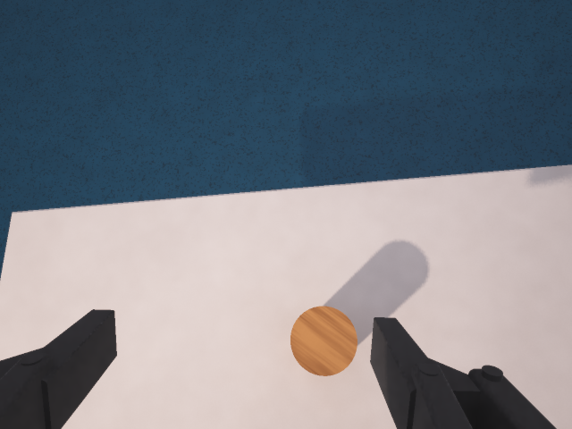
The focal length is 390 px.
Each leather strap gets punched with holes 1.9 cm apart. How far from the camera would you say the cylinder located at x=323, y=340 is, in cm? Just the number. 20.8
